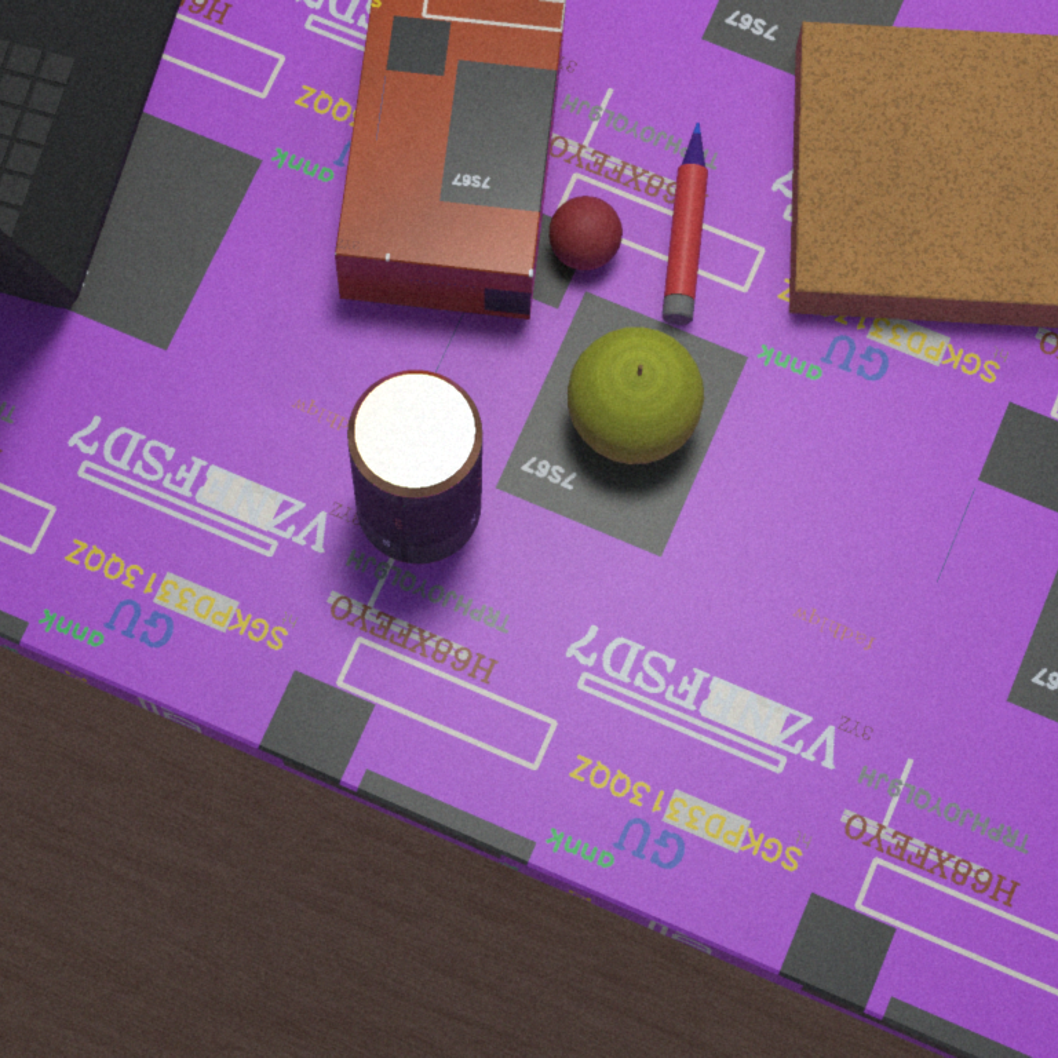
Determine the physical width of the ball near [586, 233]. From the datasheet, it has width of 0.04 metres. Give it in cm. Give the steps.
True span = 4.0 cm (as stated)
So the width is 4.0 cm.
